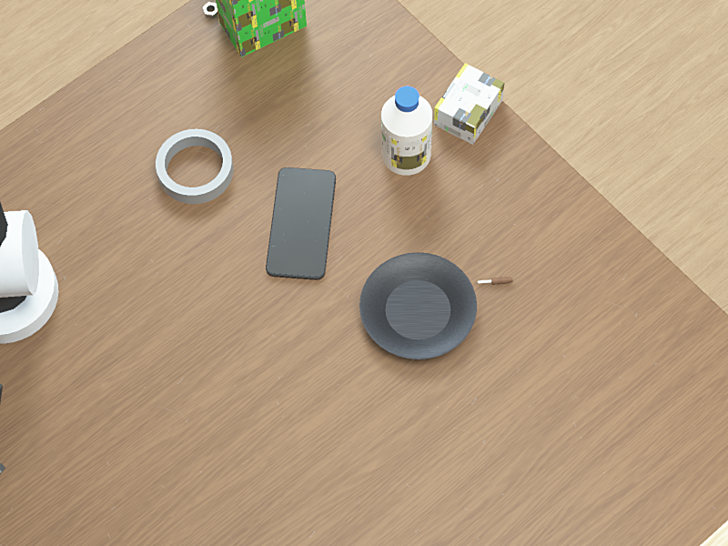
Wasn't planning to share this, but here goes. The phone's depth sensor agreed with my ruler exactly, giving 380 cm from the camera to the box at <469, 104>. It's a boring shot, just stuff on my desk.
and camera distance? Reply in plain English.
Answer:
The camera sees the box at <469, 104> at a depth of 380 cm.
